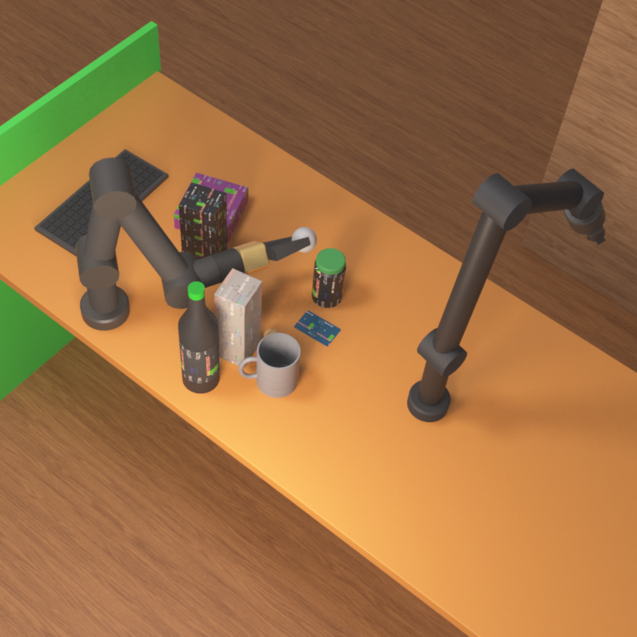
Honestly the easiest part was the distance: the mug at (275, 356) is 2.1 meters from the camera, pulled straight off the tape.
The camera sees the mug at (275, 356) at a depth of 2.1 meters.
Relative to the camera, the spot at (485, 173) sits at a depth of 3.4 meters.
